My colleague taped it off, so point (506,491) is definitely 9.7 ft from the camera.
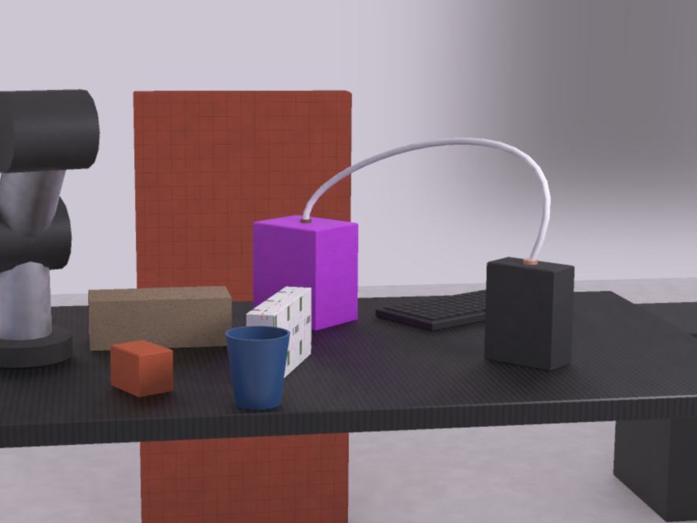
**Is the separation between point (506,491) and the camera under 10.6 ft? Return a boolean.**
true

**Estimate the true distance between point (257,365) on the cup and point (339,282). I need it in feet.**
1.2 ft

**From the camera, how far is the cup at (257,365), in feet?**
That's 4.3 ft.

